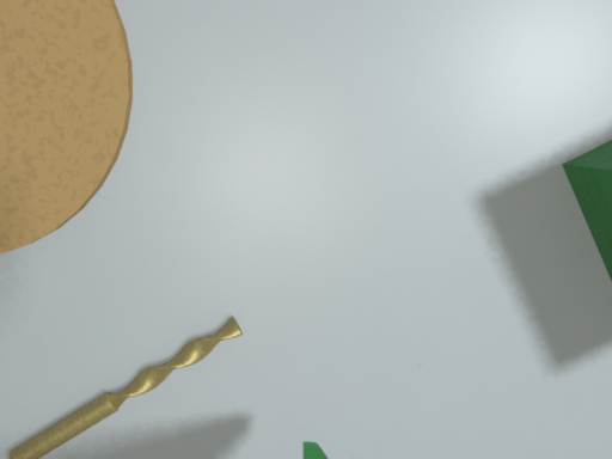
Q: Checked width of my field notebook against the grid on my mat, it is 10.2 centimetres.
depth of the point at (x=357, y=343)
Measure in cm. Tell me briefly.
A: Roughly 15.4 cm.
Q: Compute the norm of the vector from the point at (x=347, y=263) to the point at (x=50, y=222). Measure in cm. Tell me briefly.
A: ~7.3 cm
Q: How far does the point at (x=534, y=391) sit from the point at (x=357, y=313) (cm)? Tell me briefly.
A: Roughly 5.2 cm.
